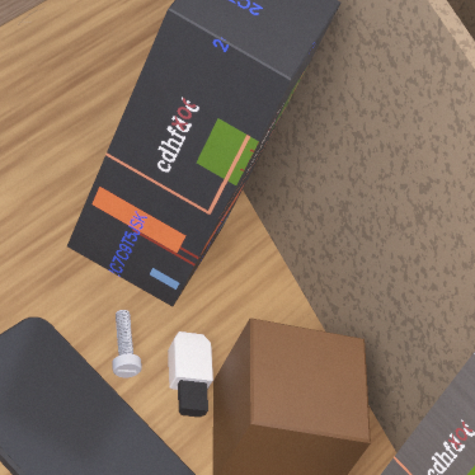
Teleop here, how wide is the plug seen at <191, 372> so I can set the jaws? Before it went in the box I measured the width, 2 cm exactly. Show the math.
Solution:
Actual size = 2.0 cm (as stated)
So the width is 2.0 cm.
